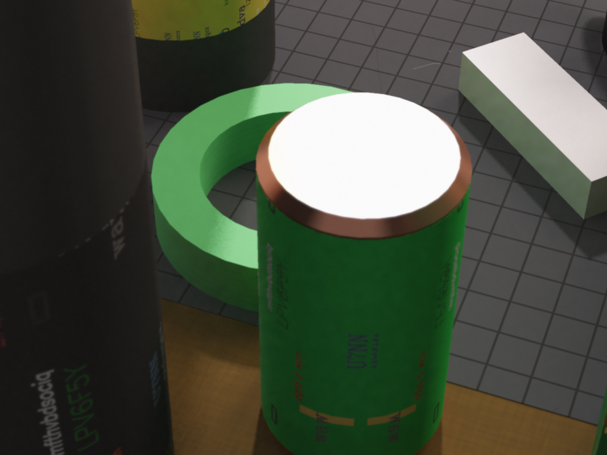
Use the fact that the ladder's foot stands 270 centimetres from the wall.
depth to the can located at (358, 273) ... 40.9 centimetres
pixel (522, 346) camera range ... 52.5 centimetres
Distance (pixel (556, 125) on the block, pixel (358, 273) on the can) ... 20.8 centimetres
